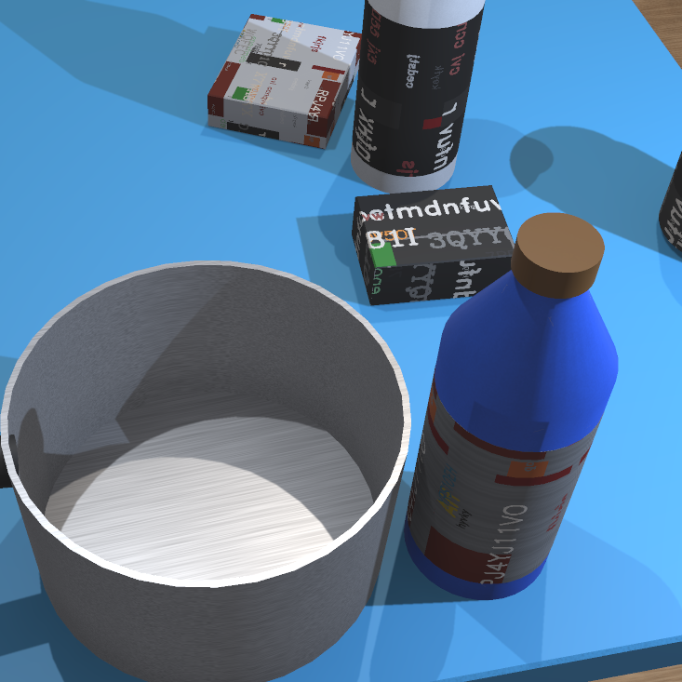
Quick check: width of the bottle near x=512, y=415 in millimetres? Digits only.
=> 65
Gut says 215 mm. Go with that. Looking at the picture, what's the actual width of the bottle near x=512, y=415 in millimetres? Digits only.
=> 65
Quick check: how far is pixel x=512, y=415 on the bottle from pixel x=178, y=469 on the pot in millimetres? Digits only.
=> 197
